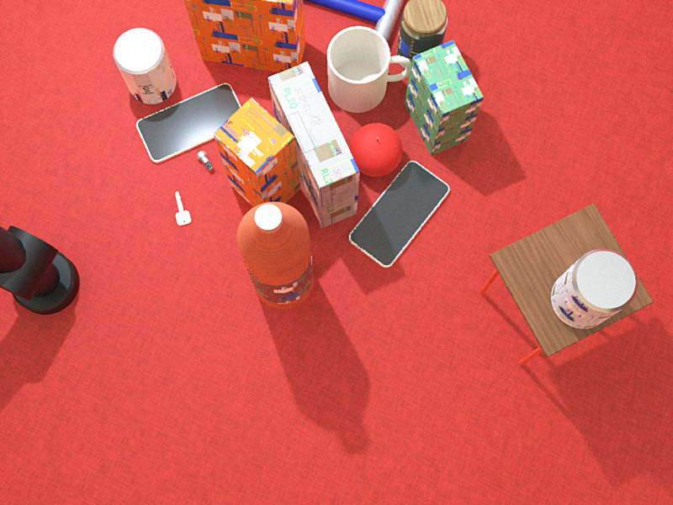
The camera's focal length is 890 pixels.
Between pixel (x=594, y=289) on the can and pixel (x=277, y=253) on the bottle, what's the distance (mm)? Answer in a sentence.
Measured point to point, pixel (x=594, y=289) on the can and pixel (x=277, y=253) on the bottle are 365 mm apart.
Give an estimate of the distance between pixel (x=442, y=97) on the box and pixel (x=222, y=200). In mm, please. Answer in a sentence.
The distance from pixel (x=442, y=97) on the box to pixel (x=222, y=200) is 366 mm.
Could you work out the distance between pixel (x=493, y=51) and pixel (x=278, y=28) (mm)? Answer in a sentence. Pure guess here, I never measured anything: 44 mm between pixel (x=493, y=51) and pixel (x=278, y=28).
A string stretched from pixel (x=493, y=51) to pixel (x=278, y=28) would measure 361 mm.
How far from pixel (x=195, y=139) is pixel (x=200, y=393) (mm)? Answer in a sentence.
Pixel (x=200, y=393) and pixel (x=195, y=139) are 385 mm apart.
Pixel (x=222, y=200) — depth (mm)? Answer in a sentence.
Relative to the camera, pixel (x=222, y=200) sits at a depth of 1339 mm.
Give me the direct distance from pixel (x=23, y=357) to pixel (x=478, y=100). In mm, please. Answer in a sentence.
The vector from pixel (x=23, y=357) to pixel (x=478, y=100) has a length of 740 mm.
